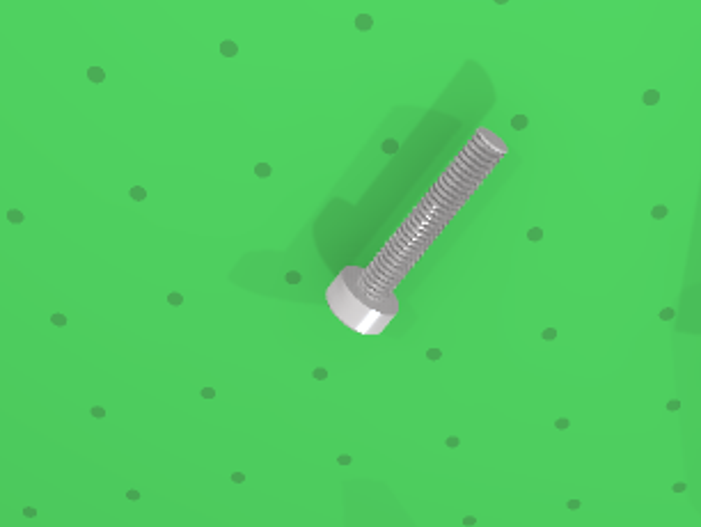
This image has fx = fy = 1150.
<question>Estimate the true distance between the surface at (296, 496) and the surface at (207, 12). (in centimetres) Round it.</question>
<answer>10cm</answer>
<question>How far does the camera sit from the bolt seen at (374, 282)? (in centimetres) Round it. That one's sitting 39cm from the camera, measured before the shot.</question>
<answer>39cm</answer>
